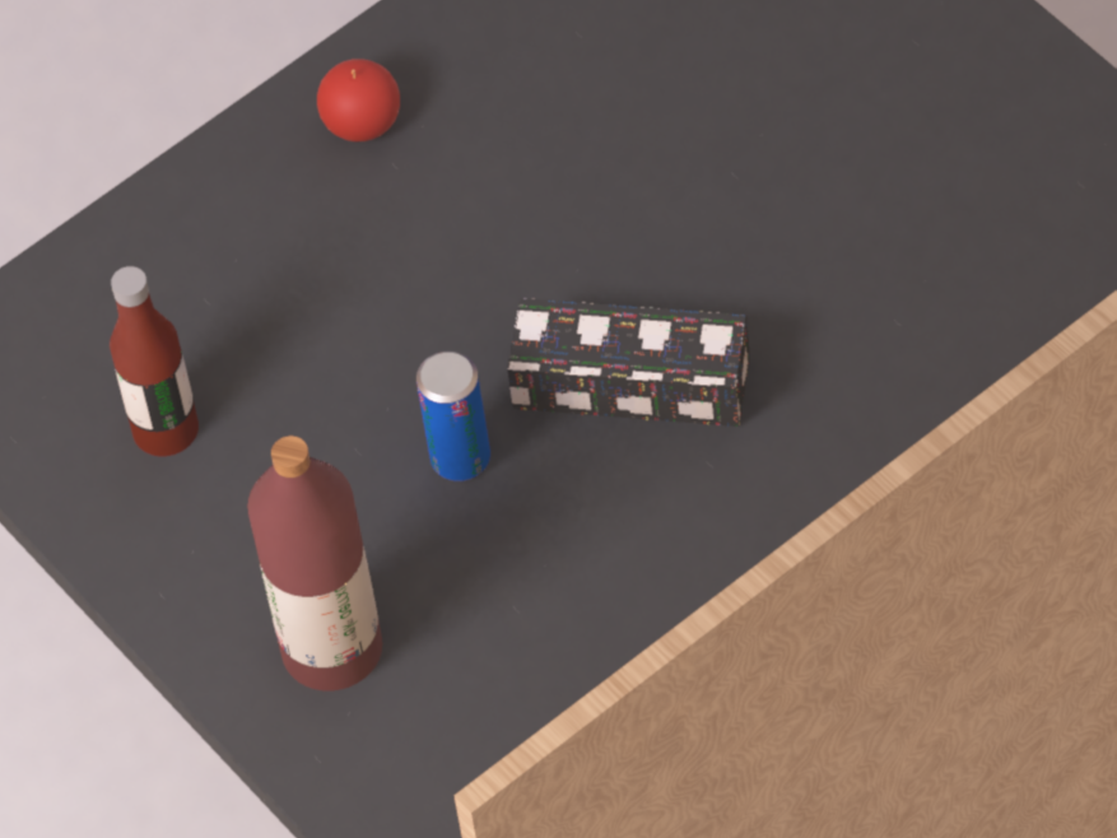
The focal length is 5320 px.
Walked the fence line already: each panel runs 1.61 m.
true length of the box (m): 0.21
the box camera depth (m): 4.64
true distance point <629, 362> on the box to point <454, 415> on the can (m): 0.17
